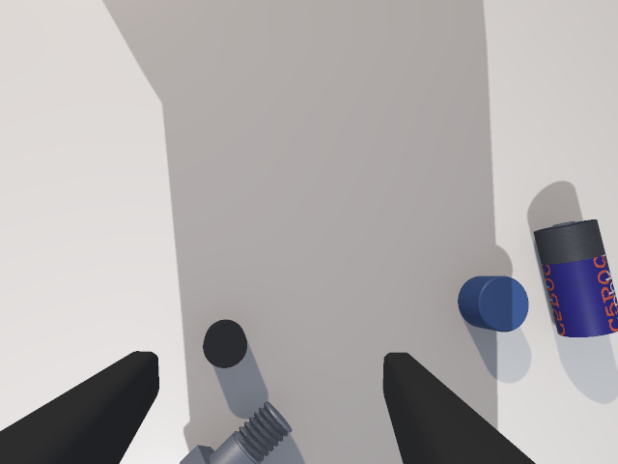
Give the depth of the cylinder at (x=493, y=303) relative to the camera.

251 mm

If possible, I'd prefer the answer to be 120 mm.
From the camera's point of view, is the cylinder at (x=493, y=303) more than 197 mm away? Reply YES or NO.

YES

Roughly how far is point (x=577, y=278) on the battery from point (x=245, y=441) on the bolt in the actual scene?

193 mm

